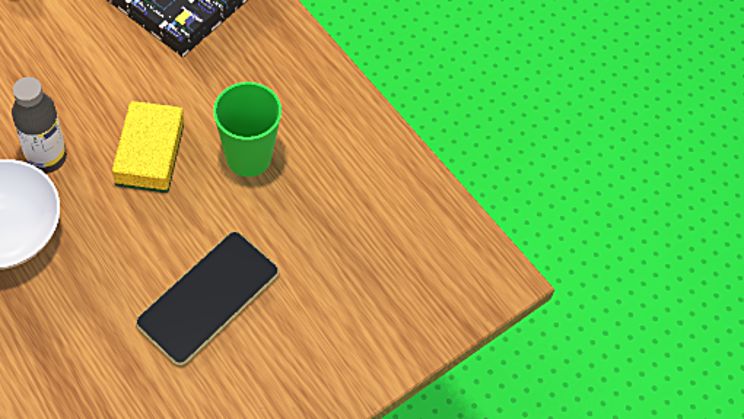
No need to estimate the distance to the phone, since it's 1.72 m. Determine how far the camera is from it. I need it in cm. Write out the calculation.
Depth = 172.0 cm (your figure)
Answer: 172.0 cm
